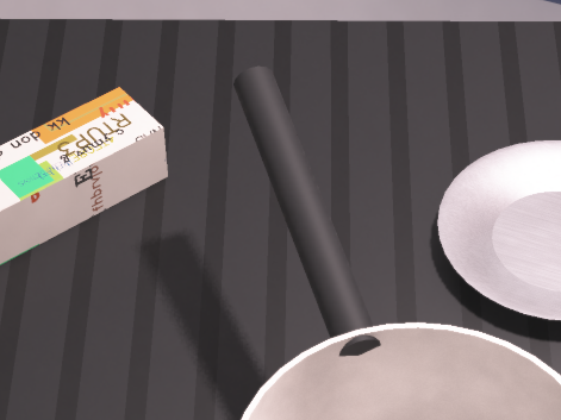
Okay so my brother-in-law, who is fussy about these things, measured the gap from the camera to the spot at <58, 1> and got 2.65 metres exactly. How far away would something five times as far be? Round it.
13.25 metres
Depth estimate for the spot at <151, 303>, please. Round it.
roughly 1.14 metres
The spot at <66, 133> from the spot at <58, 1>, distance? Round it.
roughly 1.5 metres
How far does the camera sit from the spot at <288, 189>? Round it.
roughly 1.03 metres
